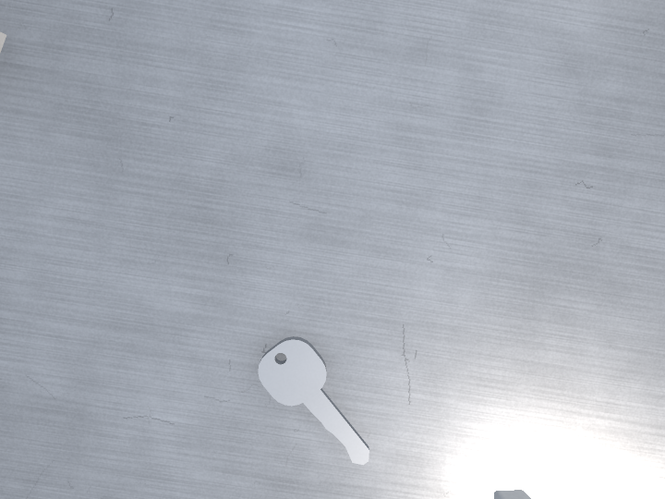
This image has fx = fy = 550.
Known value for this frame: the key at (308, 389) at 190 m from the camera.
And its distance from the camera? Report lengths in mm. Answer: I think there's been a mix-up: it looks like 187 mm, not 190 m.
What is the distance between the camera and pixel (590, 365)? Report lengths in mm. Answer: 191 mm
